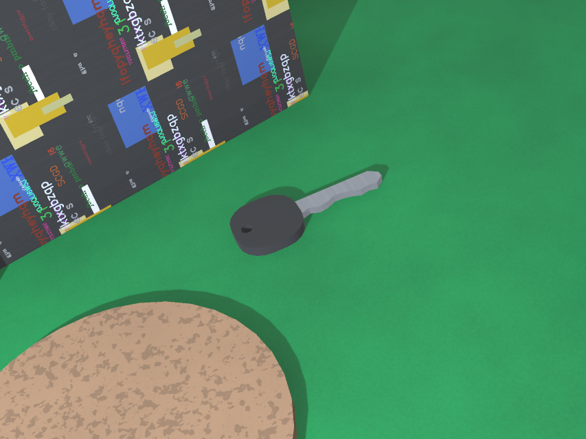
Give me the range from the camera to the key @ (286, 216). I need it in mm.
269 mm
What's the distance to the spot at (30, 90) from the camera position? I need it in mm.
257 mm
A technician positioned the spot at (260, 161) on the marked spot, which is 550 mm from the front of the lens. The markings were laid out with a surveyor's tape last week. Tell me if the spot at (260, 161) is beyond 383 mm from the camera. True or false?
True
